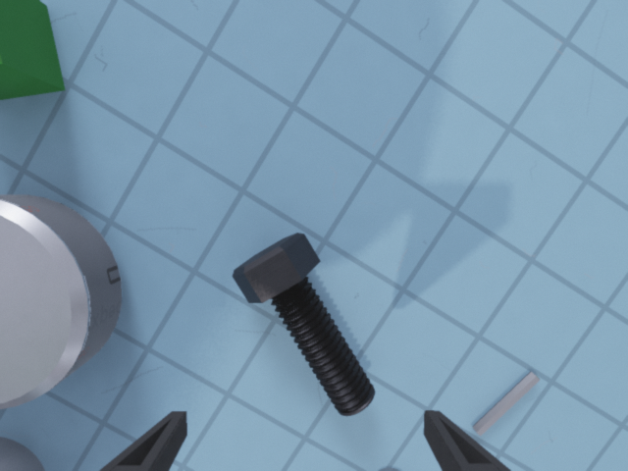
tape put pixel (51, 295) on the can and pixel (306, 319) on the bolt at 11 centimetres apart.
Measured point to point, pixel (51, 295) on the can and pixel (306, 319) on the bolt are 11 centimetres apart.
